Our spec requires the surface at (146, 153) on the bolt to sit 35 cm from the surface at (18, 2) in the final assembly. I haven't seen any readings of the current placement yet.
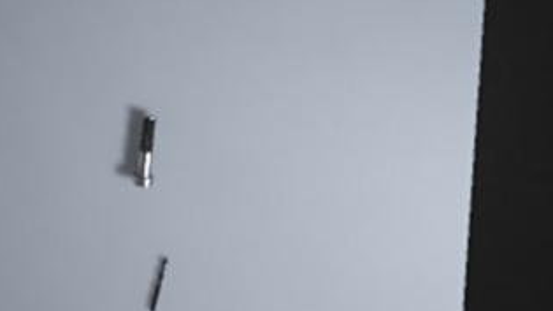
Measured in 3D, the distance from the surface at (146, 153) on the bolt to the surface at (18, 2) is 16.5 cm.
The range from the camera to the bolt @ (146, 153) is 37.1 cm.
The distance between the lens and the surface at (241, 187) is 41.8 cm.
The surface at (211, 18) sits 36.7 cm from the camera.
